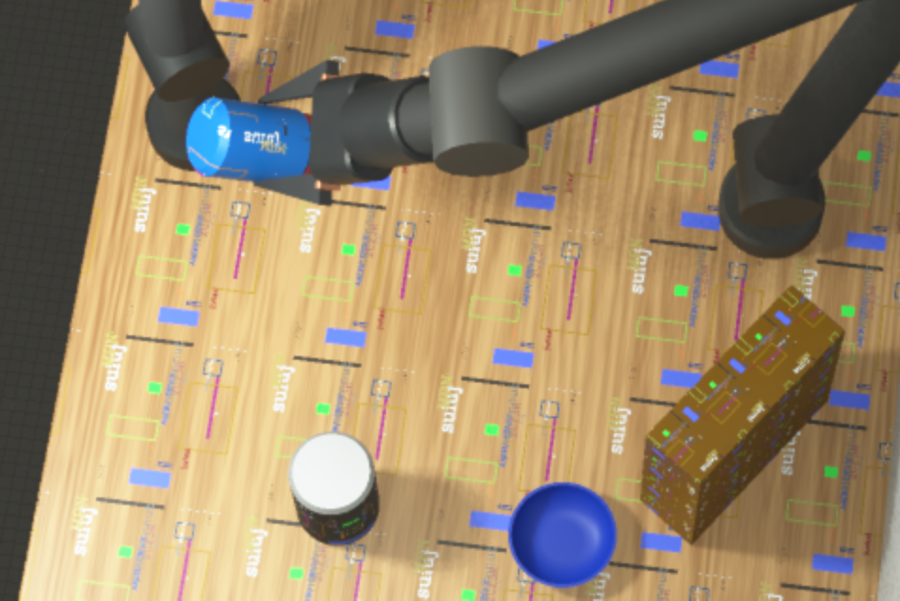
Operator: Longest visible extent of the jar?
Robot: 0.1 meters
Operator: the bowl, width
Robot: 0.09 meters
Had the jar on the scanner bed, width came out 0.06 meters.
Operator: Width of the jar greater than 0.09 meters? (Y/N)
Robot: N
